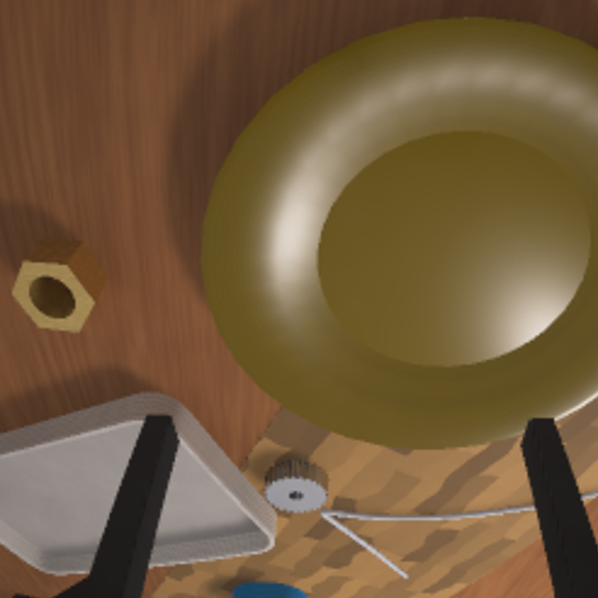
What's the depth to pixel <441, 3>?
152 mm
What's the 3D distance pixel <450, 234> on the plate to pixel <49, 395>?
206 mm
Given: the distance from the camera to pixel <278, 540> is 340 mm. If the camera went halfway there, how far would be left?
170 mm
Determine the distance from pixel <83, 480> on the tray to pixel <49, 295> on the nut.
139 mm
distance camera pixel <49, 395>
270 mm
